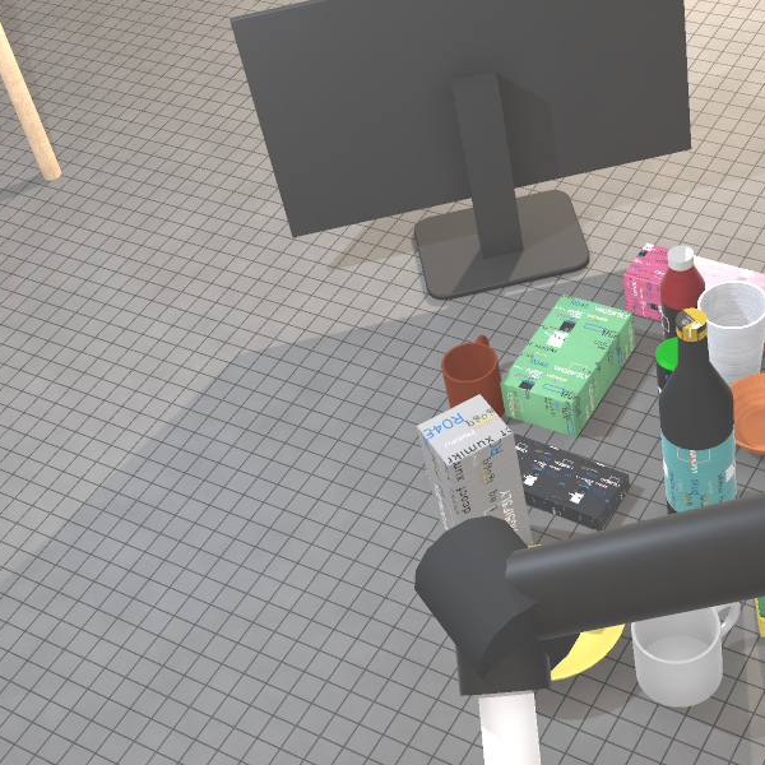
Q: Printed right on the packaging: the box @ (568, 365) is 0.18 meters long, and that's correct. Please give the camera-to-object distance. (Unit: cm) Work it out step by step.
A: Physical span ≈ 18.0 cm (as stated)
Edges: (530, 422), (605, 306)
Span in pixels = √((605 - 530)² + (422 - 306)²) = 138 px
Focal length ≈ 1560 px
Depth = focal length × physical span / span in pixels = 1560 × 18.0 / 138 = 203.5 cm
